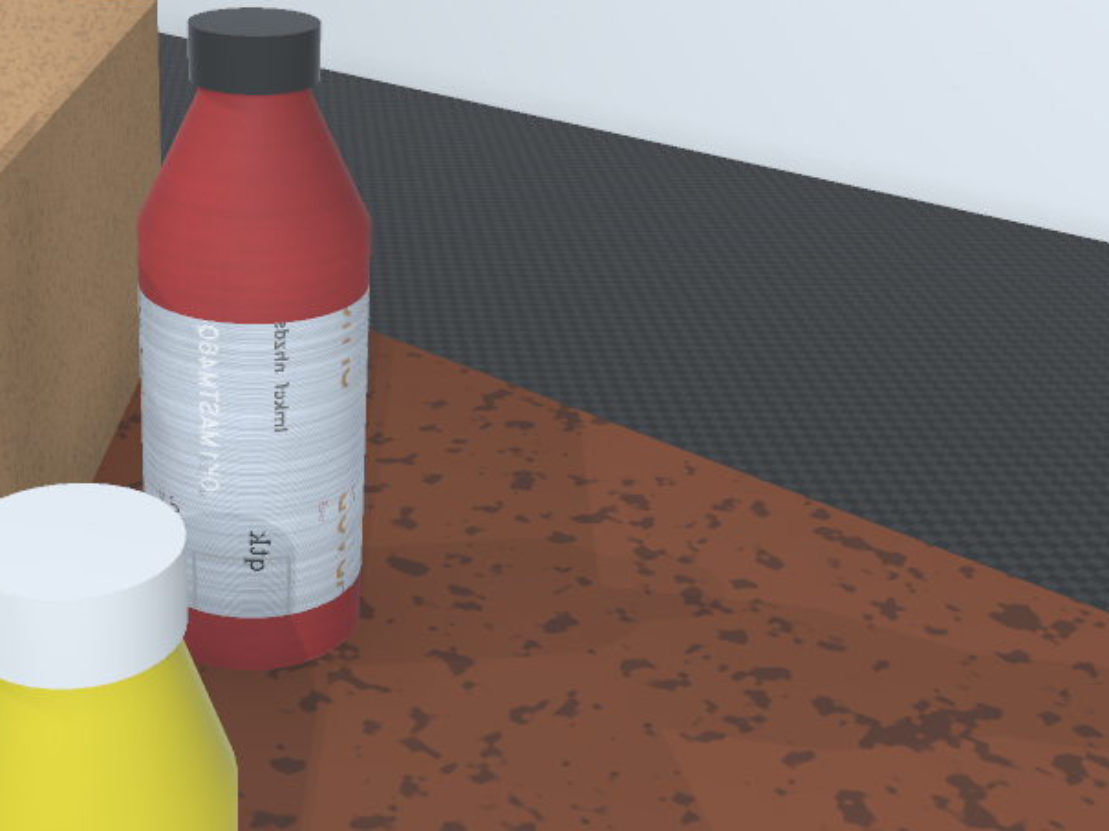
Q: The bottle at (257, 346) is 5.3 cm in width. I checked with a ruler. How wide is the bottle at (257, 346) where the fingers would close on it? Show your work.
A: Real span = 5.3 cm, as given
Answer: 5.3 cm
